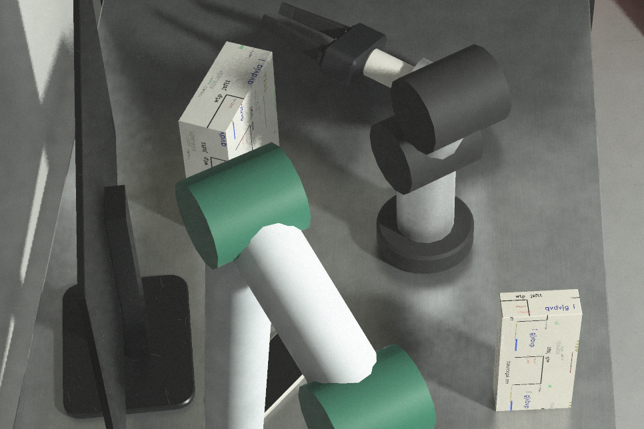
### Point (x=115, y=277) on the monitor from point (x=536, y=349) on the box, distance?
Approximately 0.52 metres

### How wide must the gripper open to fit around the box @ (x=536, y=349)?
Approximately 0.1 metres

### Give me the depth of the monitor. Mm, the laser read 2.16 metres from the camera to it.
2.16 metres

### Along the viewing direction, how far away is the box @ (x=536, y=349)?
Approximately 2.09 metres

